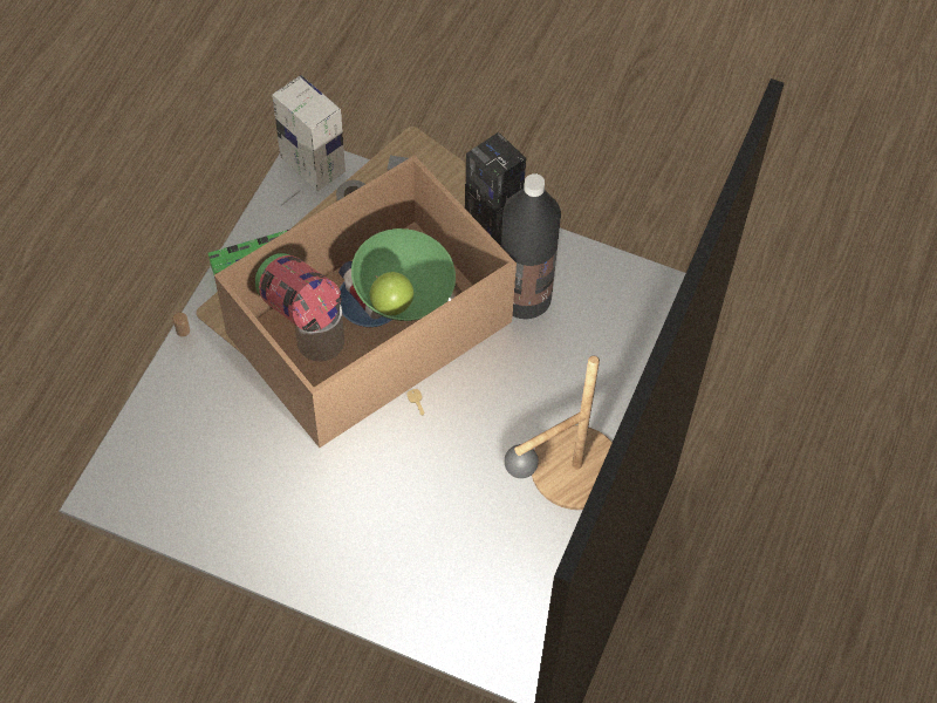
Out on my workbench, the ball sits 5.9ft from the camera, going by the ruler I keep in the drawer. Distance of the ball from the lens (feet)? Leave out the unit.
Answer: 5.9
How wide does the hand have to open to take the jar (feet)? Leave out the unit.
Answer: 0.2
